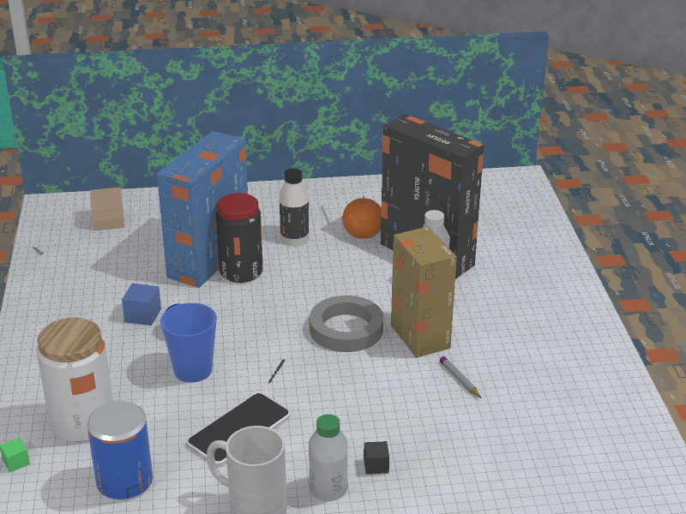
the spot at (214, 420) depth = 1.67m
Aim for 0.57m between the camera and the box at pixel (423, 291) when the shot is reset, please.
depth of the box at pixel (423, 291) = 1.73m
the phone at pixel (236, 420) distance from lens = 1.66m
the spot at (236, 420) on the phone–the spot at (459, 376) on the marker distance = 0.33m
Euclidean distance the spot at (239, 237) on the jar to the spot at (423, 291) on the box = 0.34m
